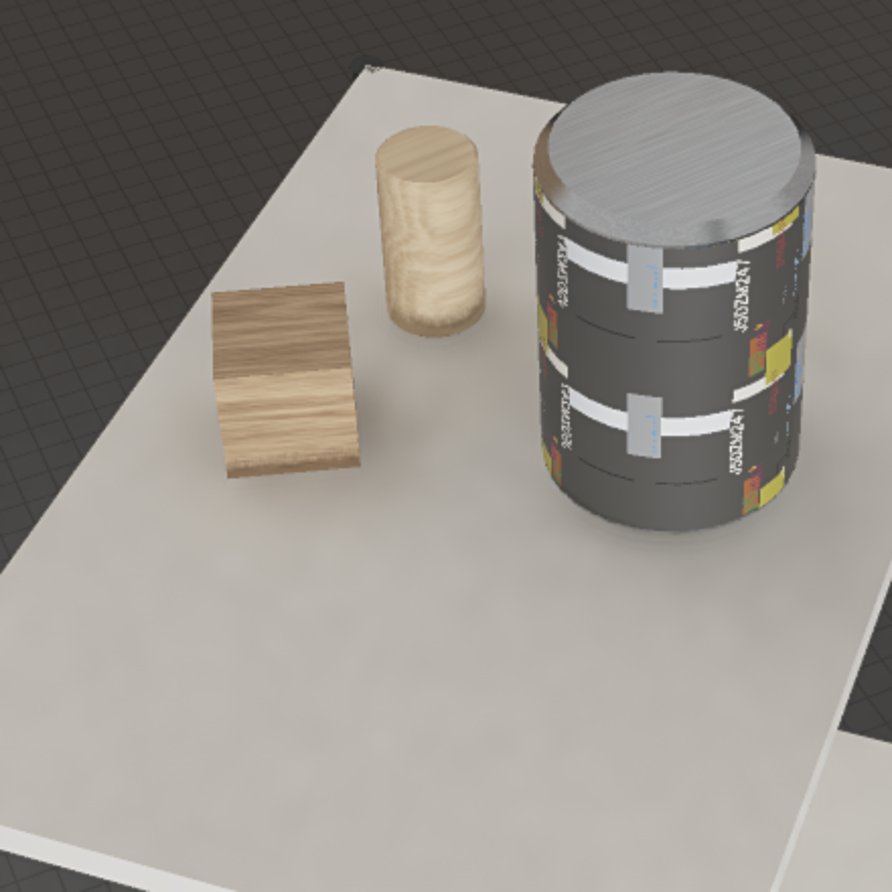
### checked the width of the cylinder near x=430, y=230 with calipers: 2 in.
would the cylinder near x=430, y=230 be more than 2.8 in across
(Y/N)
N

